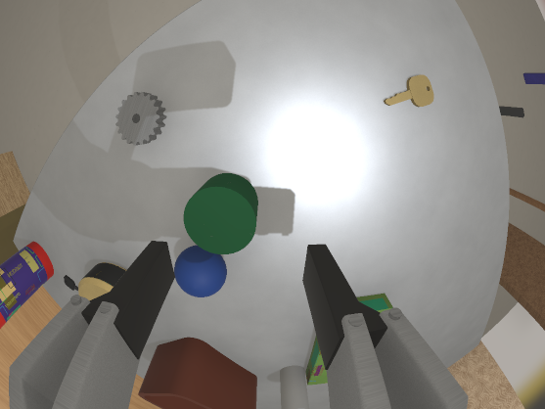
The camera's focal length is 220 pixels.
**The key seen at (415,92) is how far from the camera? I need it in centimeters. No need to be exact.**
13

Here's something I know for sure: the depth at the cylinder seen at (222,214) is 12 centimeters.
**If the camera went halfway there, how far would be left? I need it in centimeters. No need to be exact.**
6

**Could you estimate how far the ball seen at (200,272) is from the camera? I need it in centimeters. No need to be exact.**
13

